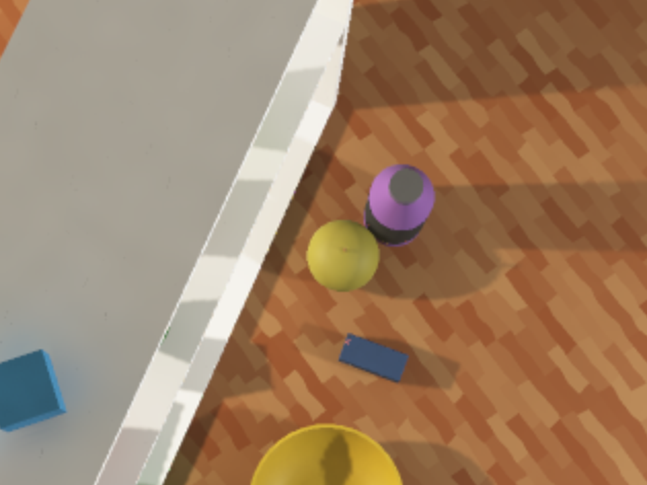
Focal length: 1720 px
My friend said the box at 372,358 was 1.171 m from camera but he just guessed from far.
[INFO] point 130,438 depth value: 1.315 m.
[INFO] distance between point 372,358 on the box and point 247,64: 0.589 m.
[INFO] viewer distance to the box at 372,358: 1.608 m.
